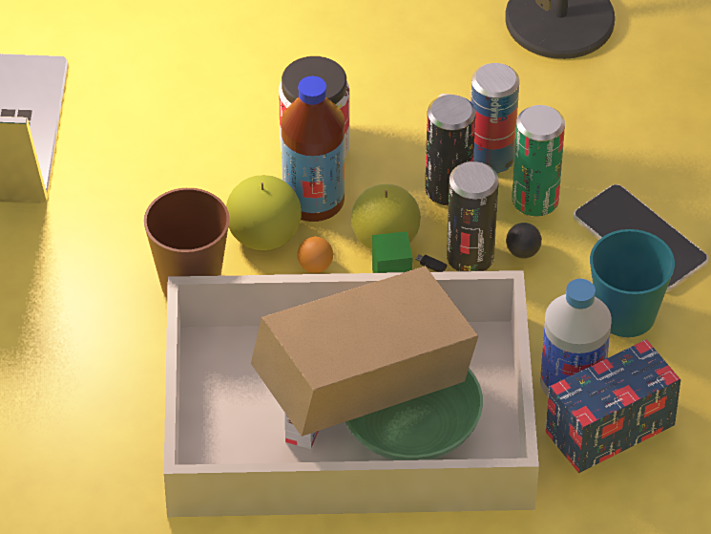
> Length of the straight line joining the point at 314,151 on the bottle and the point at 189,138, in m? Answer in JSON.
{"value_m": 0.22}
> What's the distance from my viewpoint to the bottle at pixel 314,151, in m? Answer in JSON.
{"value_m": 3.33}
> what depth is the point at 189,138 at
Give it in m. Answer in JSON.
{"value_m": 3.5}
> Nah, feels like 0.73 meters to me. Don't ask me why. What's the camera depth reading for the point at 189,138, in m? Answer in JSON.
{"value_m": 3.5}
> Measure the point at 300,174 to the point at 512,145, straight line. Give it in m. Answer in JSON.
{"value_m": 0.25}
